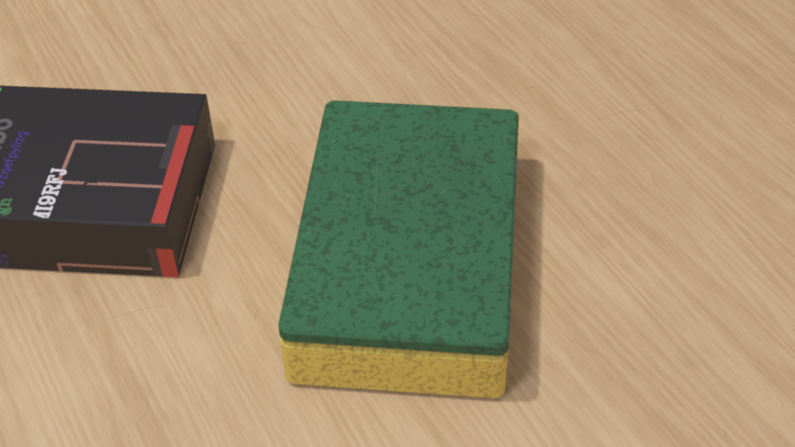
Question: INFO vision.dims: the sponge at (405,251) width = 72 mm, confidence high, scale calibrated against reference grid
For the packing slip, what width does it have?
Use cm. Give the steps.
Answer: True size = 7.2 cm (from the question)
There's nothing to calculate: the width is 7.2 cm.
